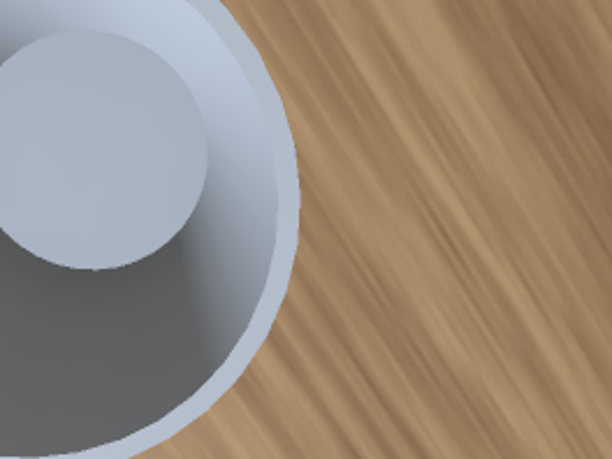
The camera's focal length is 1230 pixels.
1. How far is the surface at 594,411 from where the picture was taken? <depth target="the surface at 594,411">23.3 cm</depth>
23.3 cm
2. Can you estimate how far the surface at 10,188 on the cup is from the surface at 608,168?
10.7 cm
